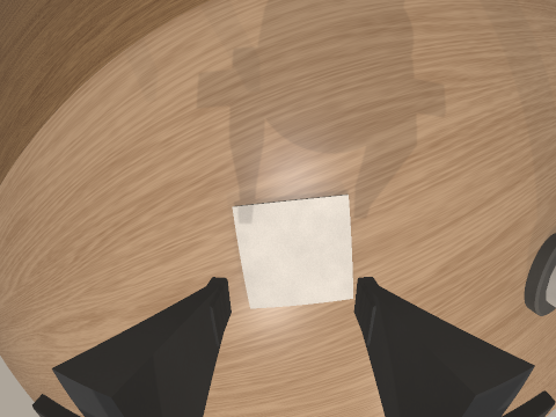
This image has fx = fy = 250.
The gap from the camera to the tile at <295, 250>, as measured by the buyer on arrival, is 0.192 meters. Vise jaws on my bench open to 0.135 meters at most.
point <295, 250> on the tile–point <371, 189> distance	0.076 meters
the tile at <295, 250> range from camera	0.192 meters
